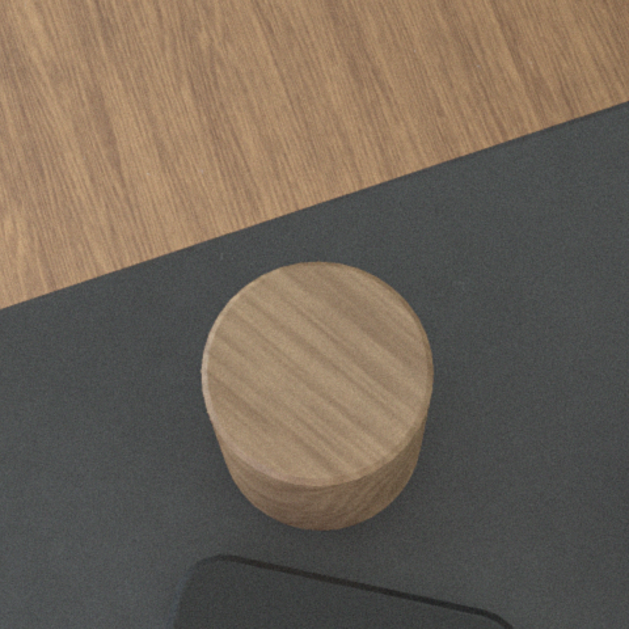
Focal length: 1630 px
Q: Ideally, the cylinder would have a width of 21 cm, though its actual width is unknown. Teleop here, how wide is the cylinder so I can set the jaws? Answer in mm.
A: 41 millimetres
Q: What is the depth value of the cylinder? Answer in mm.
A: 293 millimetres
